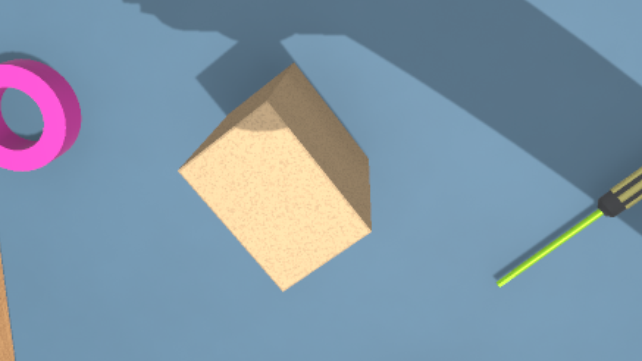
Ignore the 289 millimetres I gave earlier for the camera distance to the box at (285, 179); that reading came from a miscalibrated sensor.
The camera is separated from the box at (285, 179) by 237 millimetres.
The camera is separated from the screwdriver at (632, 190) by 320 millimetres.
